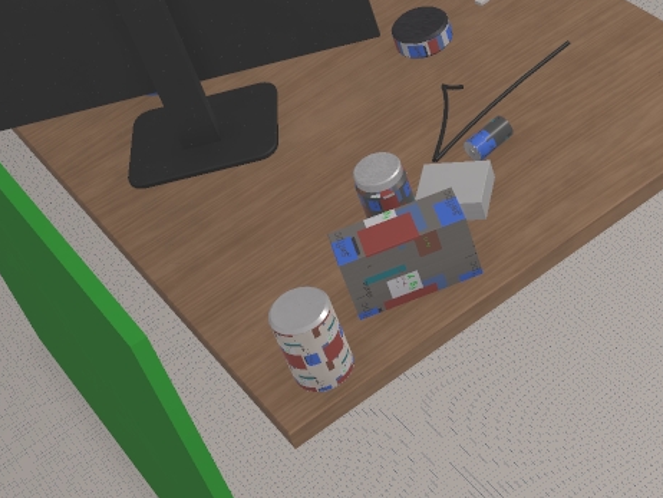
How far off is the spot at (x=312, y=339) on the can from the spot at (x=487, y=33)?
approx. 0.67 meters
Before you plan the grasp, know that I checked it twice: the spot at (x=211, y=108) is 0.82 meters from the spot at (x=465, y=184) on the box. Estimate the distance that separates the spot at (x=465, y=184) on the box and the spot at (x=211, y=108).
0.82 meters
